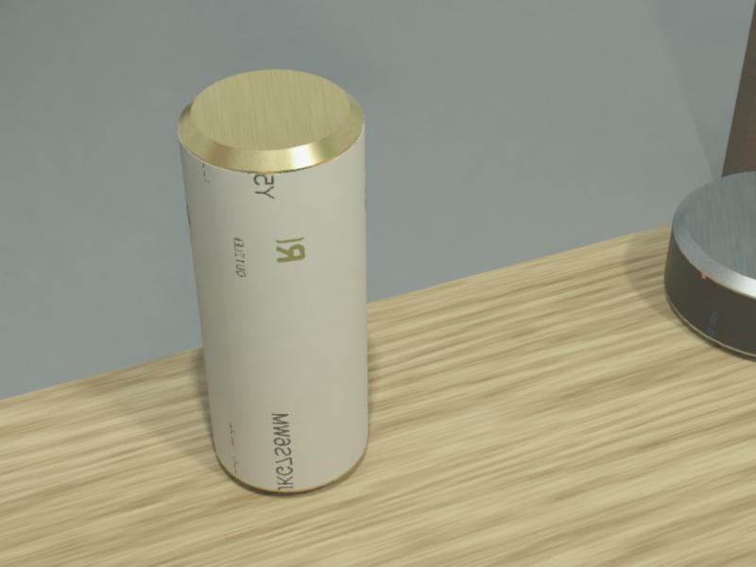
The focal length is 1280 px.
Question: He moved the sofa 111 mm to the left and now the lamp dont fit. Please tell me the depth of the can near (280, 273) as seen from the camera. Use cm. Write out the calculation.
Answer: Real size ~ 5.1 cm
Opposite edges: (196, 282), (366, 279)
Size in pixels = sqrt((366 - 196)**2 + (282 - 279)**2) = 170 px
Depth = focal length * real size / size in pixels = 1280 * 5.1 / 170 = 38.4 cm
